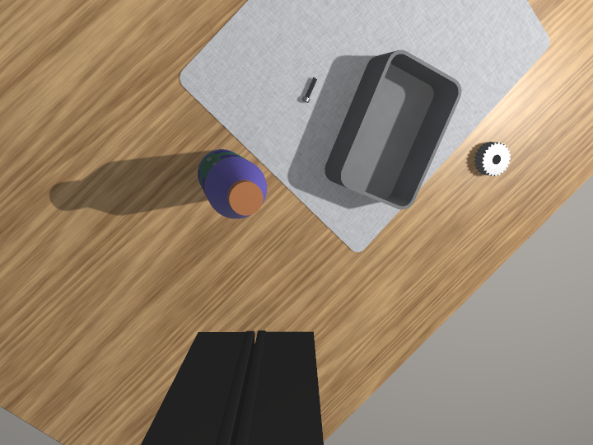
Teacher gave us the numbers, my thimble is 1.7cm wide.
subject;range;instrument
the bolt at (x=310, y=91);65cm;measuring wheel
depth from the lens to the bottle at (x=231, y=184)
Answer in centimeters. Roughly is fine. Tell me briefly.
It's 48cm away.
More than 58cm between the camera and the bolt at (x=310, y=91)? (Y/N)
Y
